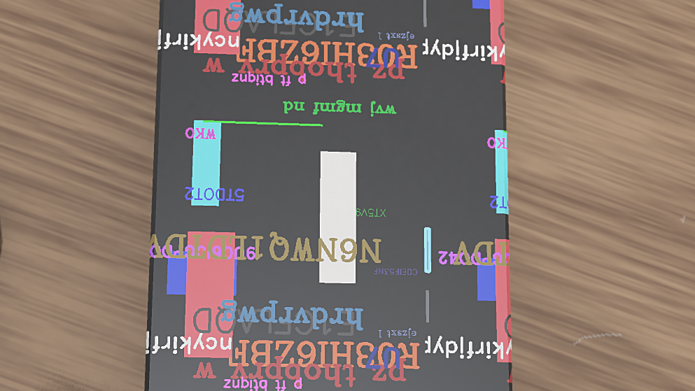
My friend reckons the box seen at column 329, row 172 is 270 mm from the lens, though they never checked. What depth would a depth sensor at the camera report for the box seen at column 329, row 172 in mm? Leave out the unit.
233
